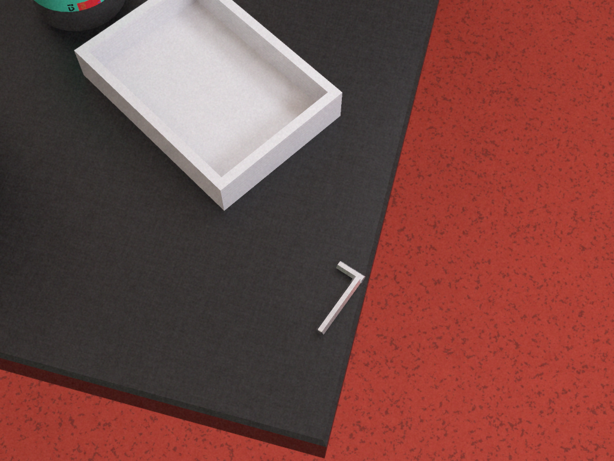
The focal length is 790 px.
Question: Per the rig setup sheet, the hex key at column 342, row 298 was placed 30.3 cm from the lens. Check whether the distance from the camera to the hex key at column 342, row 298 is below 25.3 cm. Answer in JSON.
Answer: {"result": false}

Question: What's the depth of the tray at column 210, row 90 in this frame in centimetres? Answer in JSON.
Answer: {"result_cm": 34.6}

